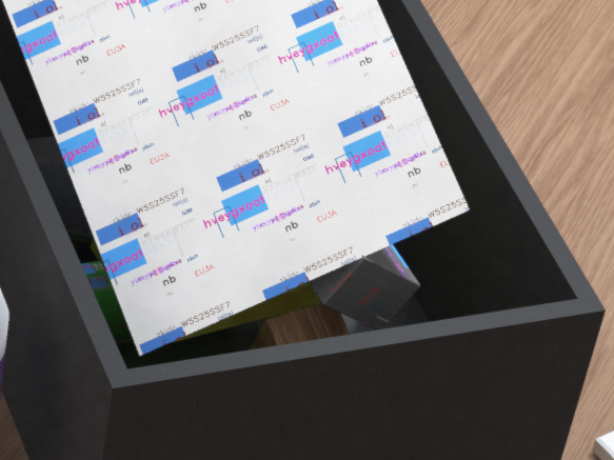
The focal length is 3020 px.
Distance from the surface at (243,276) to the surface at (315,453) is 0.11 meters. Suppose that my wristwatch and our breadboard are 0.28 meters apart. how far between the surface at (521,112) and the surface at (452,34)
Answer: 0.09 meters
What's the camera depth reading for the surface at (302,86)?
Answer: 1.76 meters
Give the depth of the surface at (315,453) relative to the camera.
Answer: 1.7 meters
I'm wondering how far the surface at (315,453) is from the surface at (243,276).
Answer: 0.11 meters
